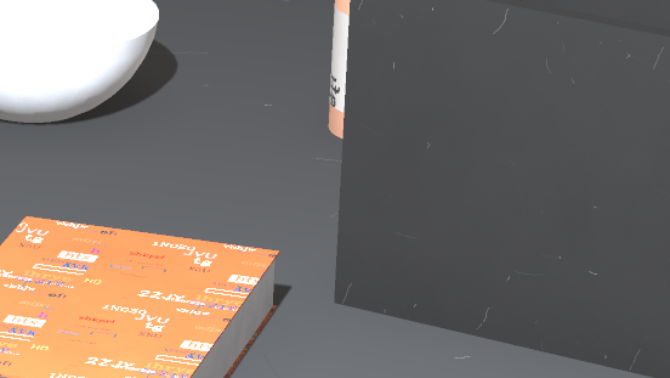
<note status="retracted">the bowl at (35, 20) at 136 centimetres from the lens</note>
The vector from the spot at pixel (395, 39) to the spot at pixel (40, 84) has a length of 30 centimetres.
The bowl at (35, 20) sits 249 centimetres from the camera.
